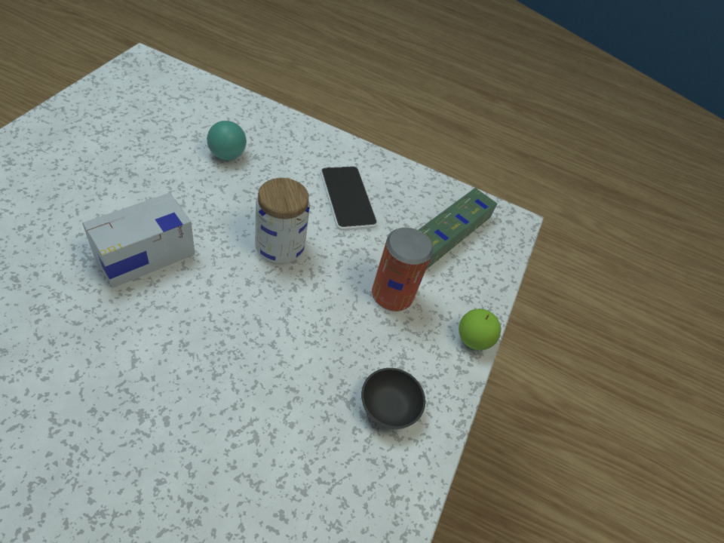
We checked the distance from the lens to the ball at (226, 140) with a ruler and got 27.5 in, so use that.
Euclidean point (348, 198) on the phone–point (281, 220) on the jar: 6.2 in
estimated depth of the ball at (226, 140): 27.5 in
